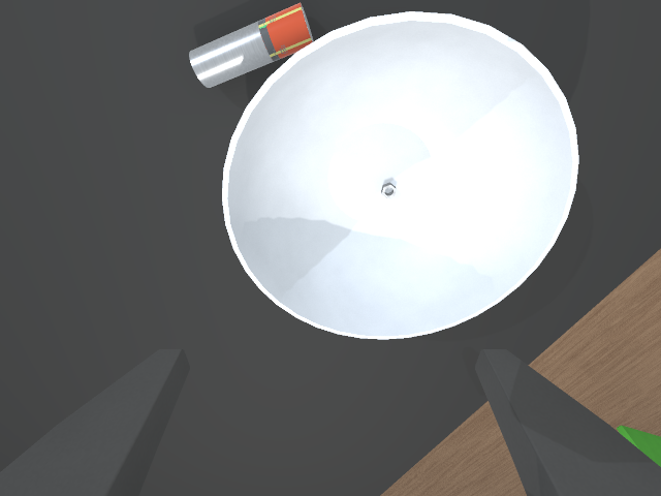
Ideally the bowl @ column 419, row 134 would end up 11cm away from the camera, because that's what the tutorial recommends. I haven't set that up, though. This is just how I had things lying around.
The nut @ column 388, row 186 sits 24cm from the camera.
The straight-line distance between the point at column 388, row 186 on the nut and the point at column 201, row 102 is 14cm.
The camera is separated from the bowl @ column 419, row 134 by 22cm.
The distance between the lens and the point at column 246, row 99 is 22cm.
